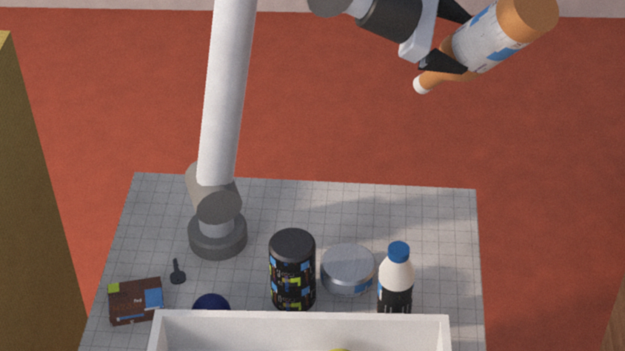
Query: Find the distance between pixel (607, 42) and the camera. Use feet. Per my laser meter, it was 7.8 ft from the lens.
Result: 7.8 ft
